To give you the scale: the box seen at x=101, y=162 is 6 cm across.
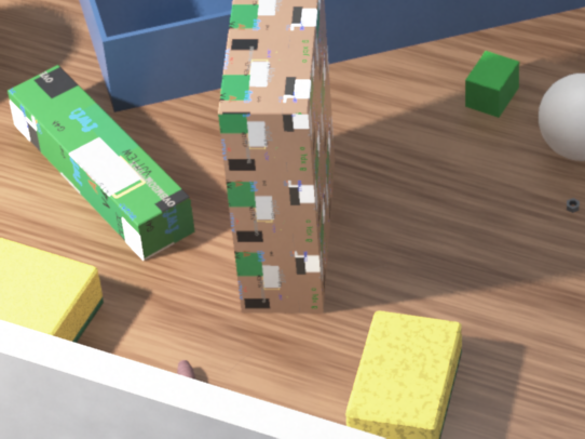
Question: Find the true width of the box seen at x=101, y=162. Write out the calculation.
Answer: True size = 6.0 cm (given)
So the width is 6.0 cm.
